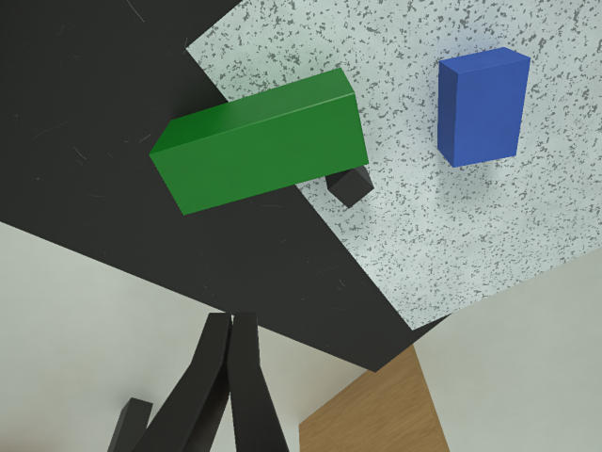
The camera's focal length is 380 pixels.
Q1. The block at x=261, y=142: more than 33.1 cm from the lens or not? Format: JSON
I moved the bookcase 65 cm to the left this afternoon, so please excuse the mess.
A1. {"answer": false}

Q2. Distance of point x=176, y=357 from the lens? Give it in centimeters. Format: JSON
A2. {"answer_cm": 178.2}

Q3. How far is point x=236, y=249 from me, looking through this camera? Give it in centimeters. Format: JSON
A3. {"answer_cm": 41.6}

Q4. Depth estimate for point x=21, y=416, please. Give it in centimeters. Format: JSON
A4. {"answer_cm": 200.9}

